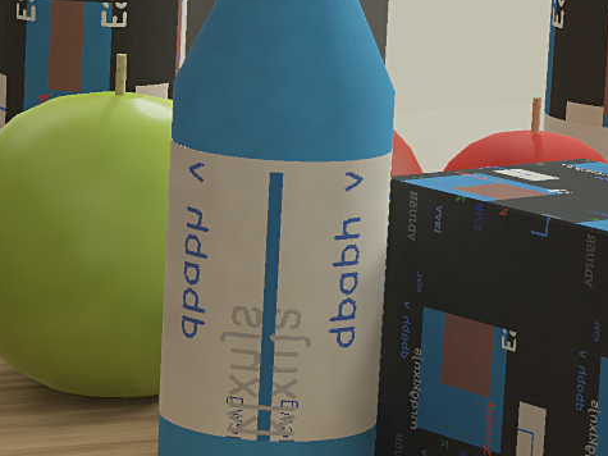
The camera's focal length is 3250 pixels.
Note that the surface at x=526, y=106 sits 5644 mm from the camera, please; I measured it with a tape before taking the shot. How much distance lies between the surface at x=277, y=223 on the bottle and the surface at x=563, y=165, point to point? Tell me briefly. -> 88 mm
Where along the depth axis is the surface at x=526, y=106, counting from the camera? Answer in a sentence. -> It's 5644 mm away.
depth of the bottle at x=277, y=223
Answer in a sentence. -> The depth is 588 mm.
